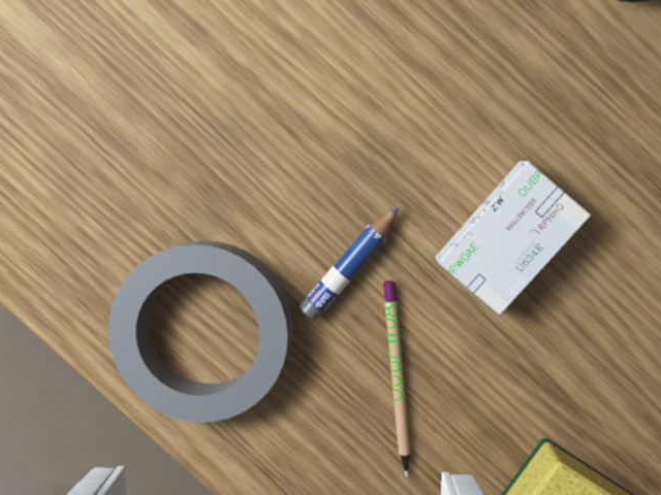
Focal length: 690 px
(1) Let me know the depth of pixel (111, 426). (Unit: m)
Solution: 0.908
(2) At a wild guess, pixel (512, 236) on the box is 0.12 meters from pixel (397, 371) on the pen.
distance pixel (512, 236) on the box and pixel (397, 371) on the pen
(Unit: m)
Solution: 0.109
